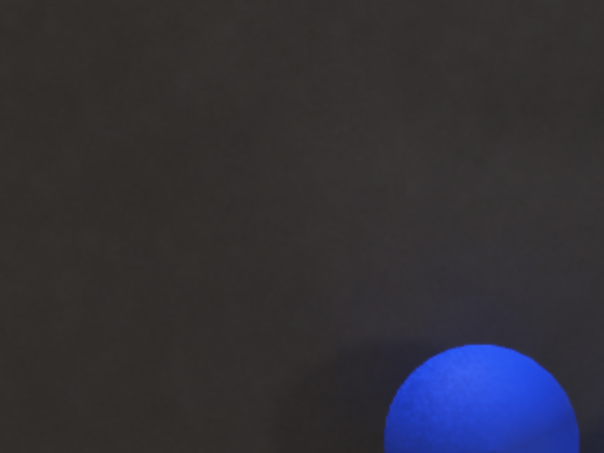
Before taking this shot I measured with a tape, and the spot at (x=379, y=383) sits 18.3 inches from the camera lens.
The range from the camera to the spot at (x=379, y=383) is 18.3 inches.
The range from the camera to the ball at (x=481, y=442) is 17.1 inches.
